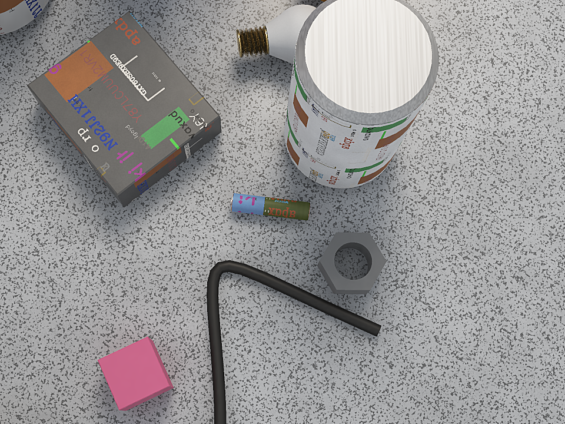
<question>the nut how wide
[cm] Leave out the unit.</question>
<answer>3.2</answer>
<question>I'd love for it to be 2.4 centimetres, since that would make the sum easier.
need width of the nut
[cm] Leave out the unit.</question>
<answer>3.2</answer>
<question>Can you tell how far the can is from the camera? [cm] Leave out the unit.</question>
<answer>39.3</answer>
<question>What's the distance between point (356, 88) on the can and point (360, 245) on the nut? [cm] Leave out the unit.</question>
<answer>12</answer>
